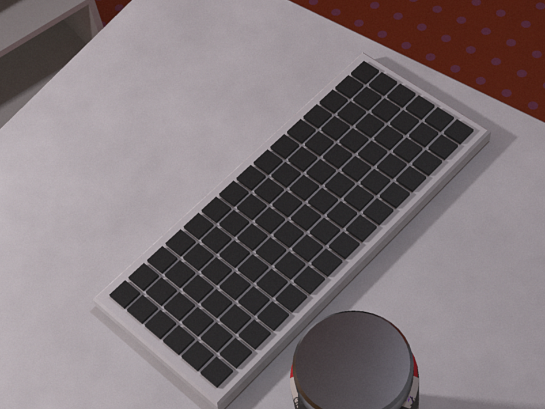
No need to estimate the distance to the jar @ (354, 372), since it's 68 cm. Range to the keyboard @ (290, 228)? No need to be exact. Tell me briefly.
The camera is 86 cm from the keyboard @ (290, 228).
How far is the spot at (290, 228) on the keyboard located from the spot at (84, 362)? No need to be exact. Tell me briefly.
Straight line: 18 cm.
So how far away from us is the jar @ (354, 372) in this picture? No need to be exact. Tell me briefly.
It's 68 cm, as stated.
